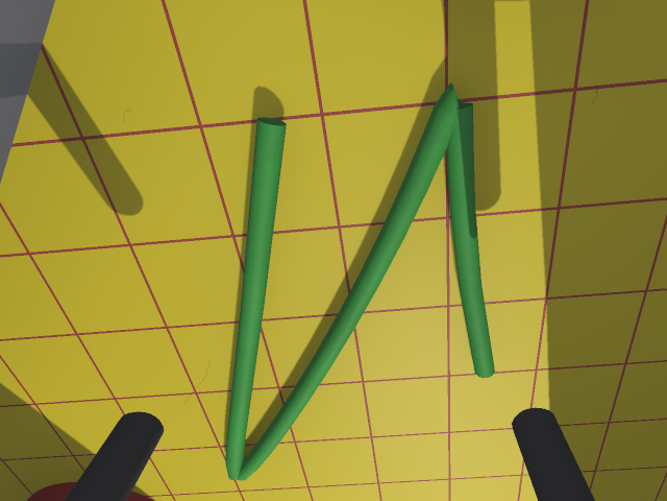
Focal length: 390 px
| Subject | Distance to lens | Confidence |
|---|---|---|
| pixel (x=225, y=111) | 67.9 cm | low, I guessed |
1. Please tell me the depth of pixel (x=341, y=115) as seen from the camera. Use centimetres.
about 9.5 cm
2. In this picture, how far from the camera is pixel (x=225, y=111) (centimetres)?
about 9.8 cm
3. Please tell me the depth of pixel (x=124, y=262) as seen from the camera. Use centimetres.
about 12.2 cm
